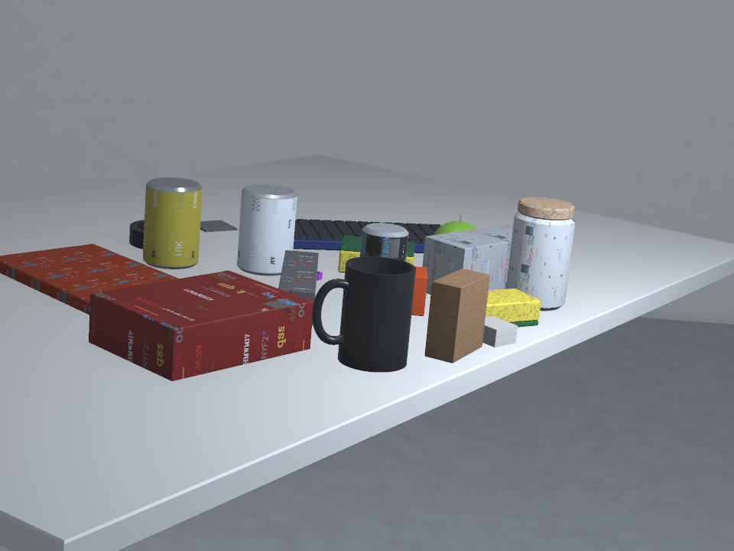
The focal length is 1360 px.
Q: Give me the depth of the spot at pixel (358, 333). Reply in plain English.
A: About 4.8 feet.
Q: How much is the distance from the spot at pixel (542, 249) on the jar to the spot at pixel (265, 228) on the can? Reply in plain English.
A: Looks like 1.2 feet.
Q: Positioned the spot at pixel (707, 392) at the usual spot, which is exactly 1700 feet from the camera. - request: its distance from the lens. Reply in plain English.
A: 1700 feet can't be right. It looks like about 14.1 feet.
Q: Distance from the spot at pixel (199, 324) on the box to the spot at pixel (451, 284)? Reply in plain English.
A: 1 foot or so.
